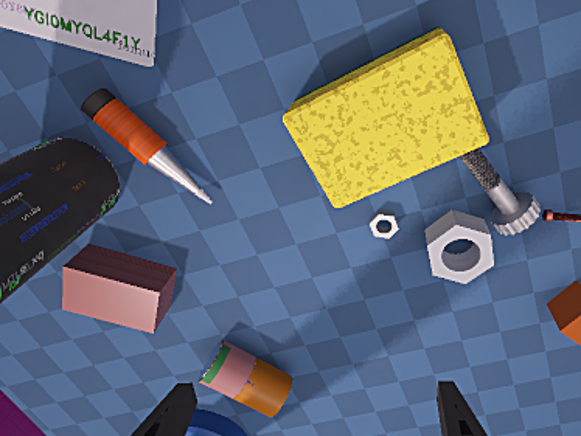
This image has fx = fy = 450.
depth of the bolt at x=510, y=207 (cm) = 24.3
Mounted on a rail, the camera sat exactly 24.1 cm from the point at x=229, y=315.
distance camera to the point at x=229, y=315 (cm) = 24.1
